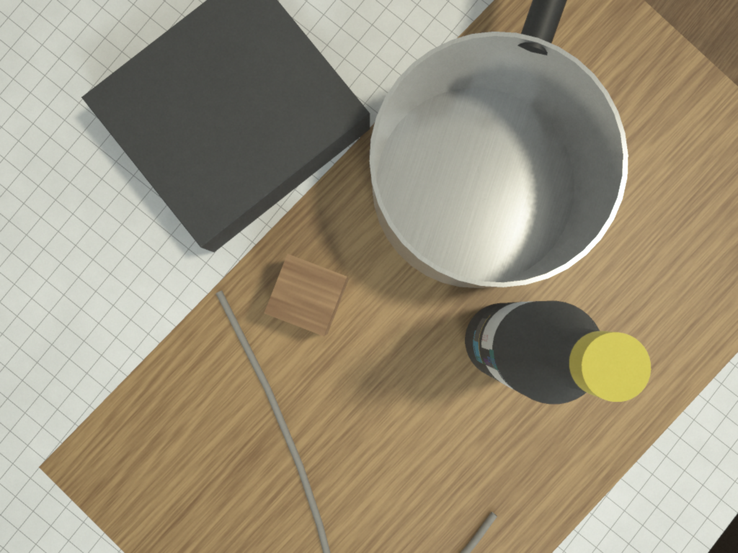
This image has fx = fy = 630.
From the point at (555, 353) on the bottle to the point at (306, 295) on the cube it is 20.2 cm.
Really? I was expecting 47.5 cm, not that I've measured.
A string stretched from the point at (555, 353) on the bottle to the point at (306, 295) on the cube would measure 20.2 cm.
